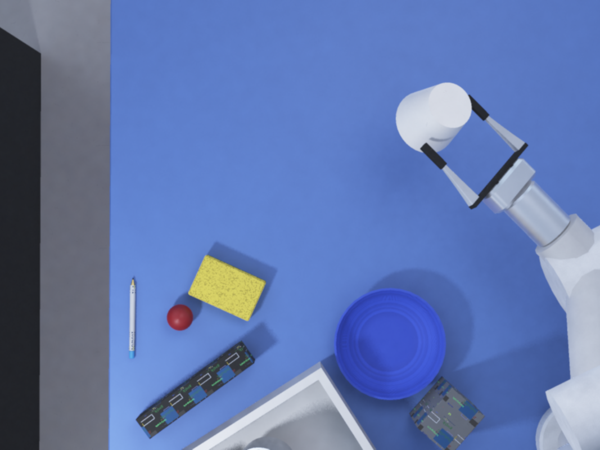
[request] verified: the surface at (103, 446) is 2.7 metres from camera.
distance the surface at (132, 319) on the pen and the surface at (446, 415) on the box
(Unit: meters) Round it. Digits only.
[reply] 0.5
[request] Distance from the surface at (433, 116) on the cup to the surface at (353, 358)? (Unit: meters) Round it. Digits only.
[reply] 0.4
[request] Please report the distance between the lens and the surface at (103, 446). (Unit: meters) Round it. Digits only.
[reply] 2.7
